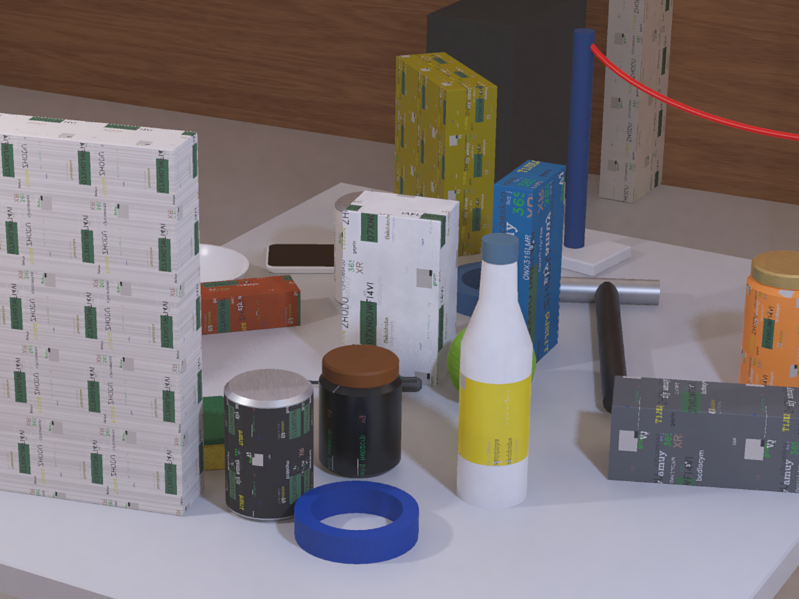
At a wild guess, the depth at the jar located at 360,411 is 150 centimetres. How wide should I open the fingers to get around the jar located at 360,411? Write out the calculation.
Distance from the camera ~ 180.6 cm
Endpoints: (319, 410), (402, 411)
Apparent size = sqrt((402 - 319)**2 + (411 - 410)**2) = 83 px
Focal length ~ 2090 px
Physical size = distance from the camera * apparent size / focal length = 180.6 * 83 / 2090 = 7.2 cm
